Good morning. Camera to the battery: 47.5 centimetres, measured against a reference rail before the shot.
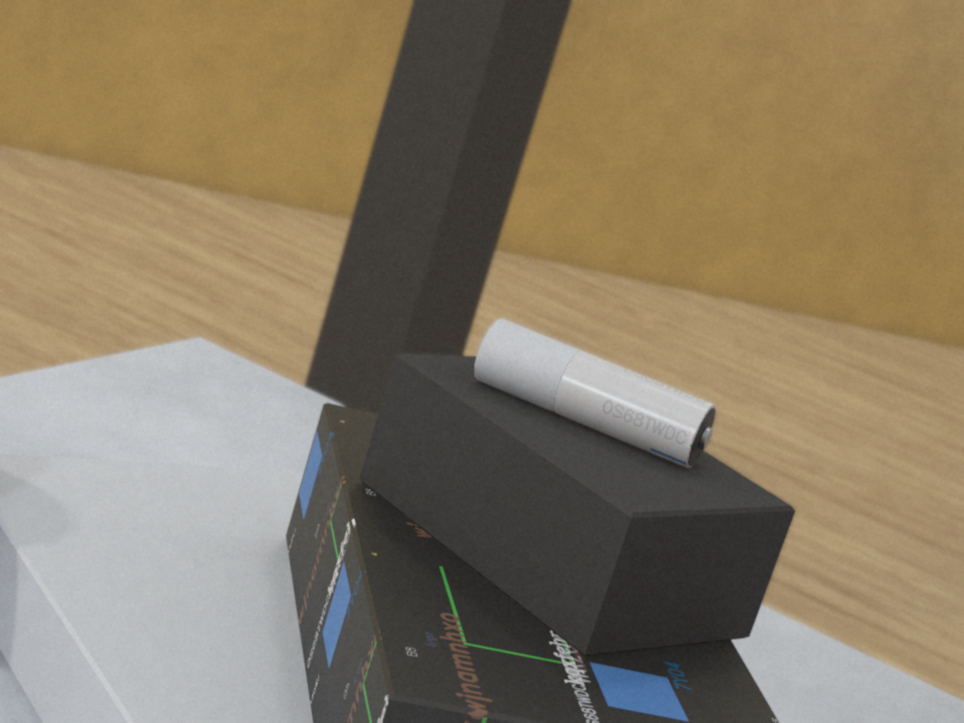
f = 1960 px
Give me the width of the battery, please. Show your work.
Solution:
Depth ≈ 47.5 cm (from the question)
Opposite edges: (582, 423), (608, 361)
Size in pixels = sqrt((608 - 582)^2 + (423 - 361)^2) = 67 px
Actual size = depth * size in pixels / focal length = 47.5 * 67 / 1960 = 1.6 cm
